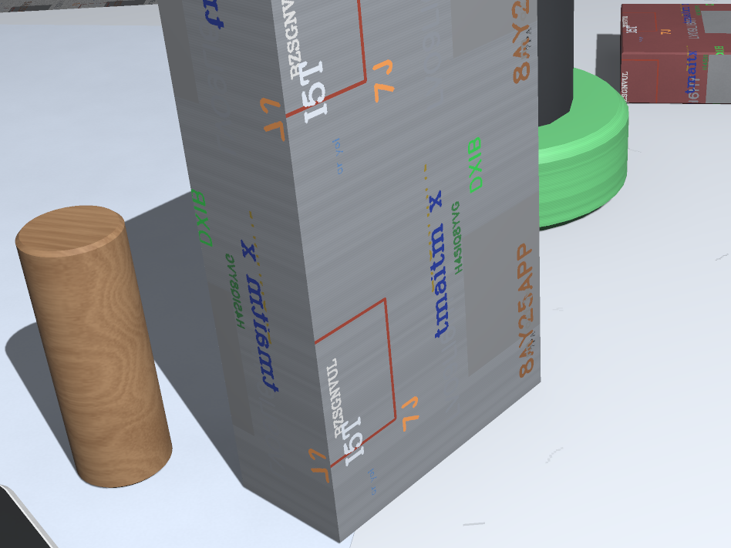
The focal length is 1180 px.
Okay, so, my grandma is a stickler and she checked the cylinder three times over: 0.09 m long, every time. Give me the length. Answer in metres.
0.09 m
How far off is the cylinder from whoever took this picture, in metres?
0.345 m
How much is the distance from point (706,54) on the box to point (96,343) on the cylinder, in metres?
0.379 m
